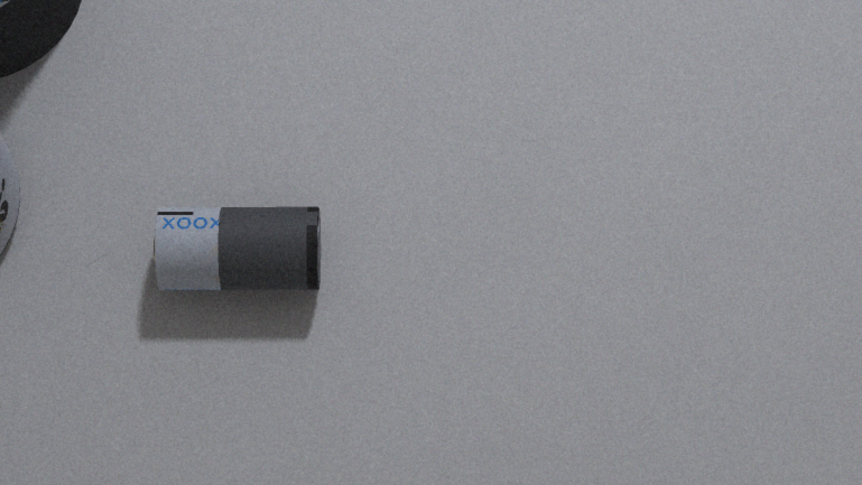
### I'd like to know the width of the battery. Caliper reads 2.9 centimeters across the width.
2.9 centimeters

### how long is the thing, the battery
5.8 centimeters

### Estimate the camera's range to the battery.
54.5 centimeters

